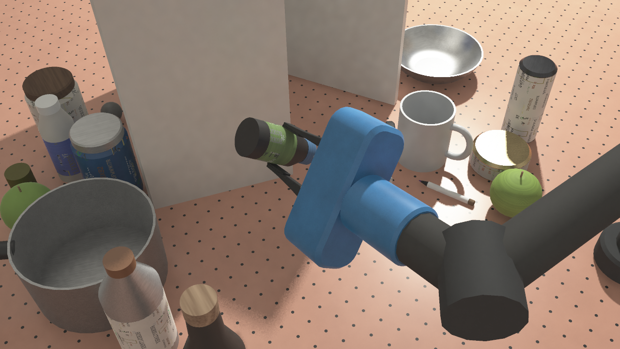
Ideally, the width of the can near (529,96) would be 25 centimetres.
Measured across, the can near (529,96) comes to 5 centimetres.
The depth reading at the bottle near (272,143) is 66 centimetres.
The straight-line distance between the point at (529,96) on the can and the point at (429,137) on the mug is 16 centimetres.
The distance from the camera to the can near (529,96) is 88 centimetres.
